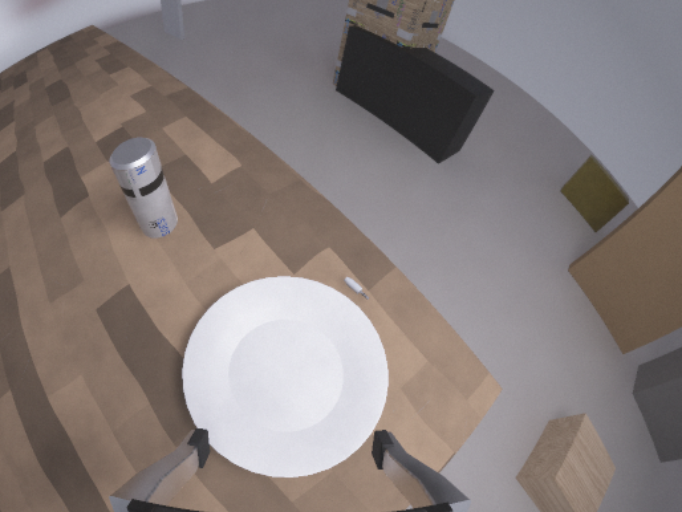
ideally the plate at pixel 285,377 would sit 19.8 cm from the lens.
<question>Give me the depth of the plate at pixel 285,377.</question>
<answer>30.9 cm</answer>
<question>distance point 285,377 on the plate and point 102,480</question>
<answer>24.1 cm</answer>
